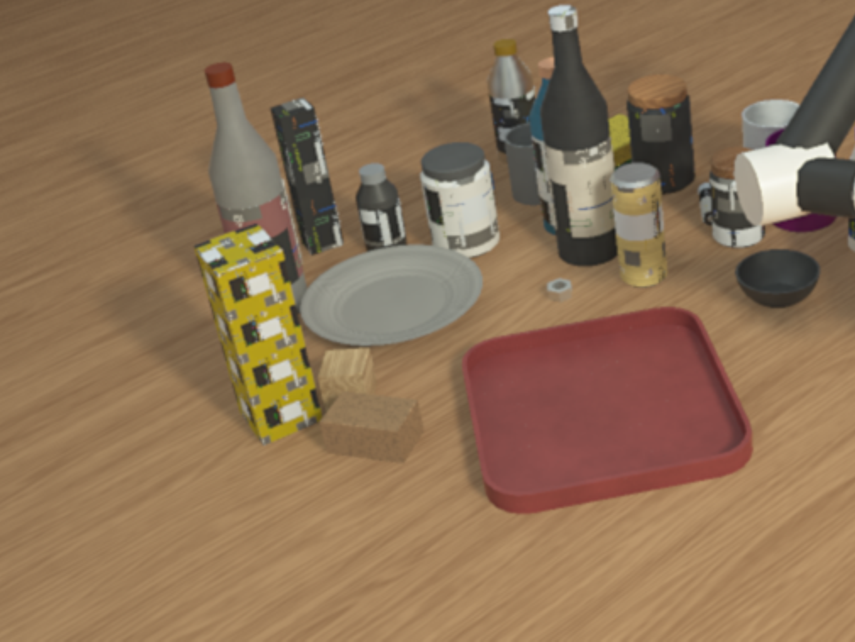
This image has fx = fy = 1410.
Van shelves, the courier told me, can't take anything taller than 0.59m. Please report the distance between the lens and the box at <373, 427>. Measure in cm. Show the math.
Physical span ≈ 6.3 cm
Opposite edges: (367, 458), (375, 394)
Span in the image = √((375 - 367)² + (458 - 394)²) = 64 px
Distance = focal length · physical span / span in the image = 1410 · 6.3 / 64 = 138.8 cm
